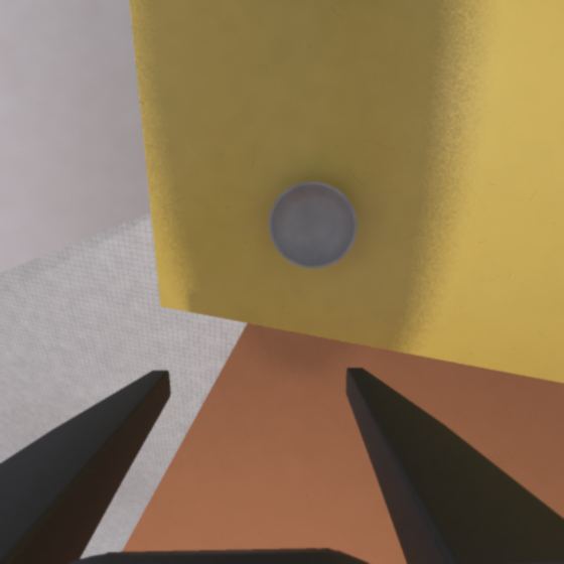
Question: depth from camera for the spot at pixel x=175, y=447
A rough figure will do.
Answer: 2.03 metres.

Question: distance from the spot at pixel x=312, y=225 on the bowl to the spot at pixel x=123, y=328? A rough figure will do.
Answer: 1.61 metres.

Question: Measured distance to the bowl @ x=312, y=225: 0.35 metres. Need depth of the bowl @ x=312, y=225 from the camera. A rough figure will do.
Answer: 0.35 metres.

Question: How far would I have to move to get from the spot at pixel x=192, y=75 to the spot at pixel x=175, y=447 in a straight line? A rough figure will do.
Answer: 2.19 metres.

